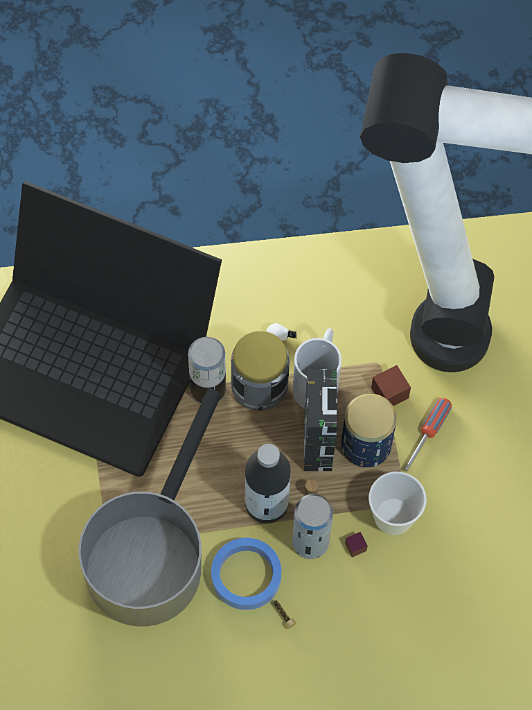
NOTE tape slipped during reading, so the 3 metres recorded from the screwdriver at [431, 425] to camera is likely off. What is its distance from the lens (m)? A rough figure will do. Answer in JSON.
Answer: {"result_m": 2.9}
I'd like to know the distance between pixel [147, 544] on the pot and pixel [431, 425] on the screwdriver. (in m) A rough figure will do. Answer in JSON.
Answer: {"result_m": 0.4}
